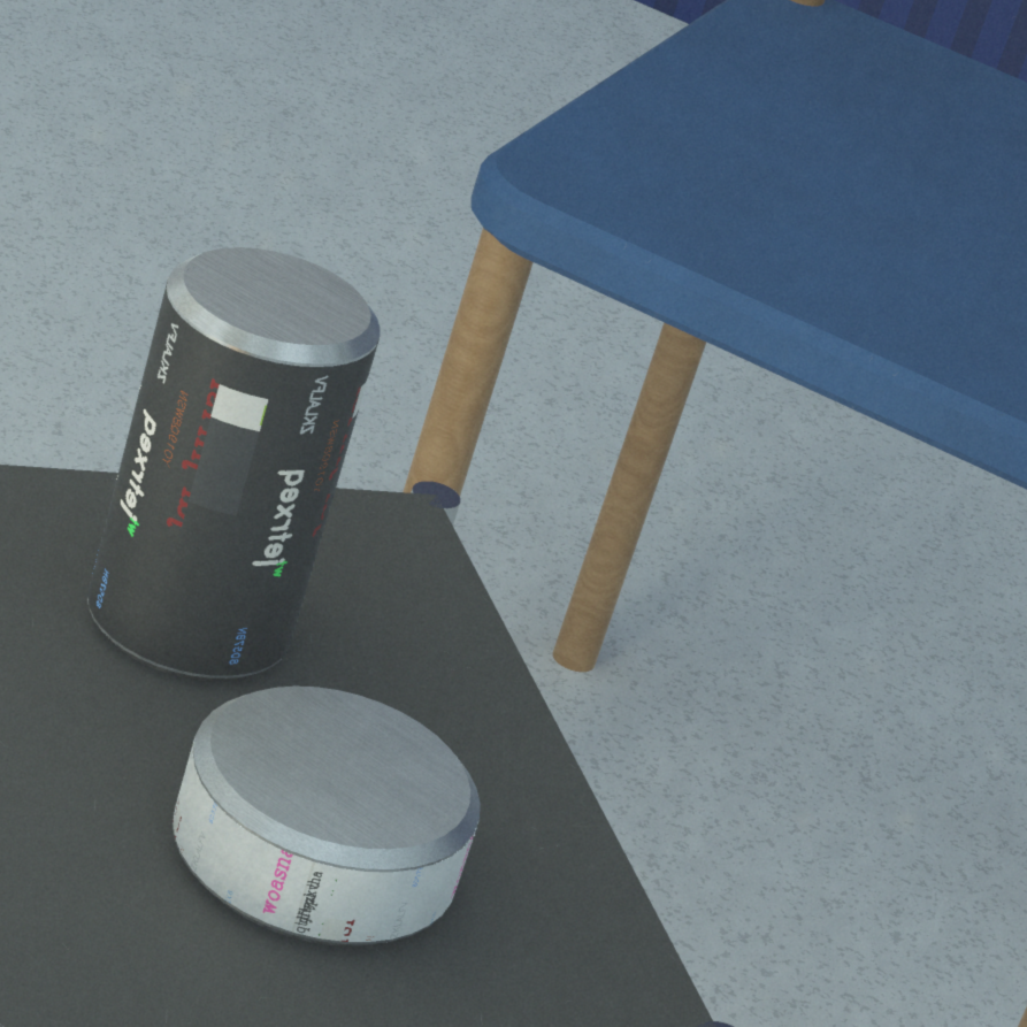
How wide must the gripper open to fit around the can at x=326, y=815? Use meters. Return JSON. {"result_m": 0.083}
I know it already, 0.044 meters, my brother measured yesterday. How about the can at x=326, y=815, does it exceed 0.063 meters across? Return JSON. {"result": false}
